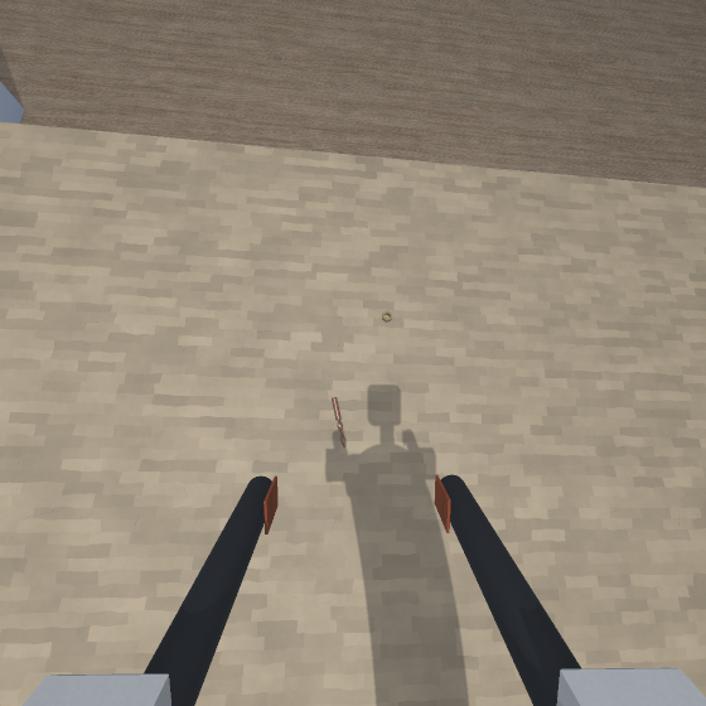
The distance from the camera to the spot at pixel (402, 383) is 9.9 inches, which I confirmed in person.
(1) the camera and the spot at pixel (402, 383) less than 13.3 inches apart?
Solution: Yes
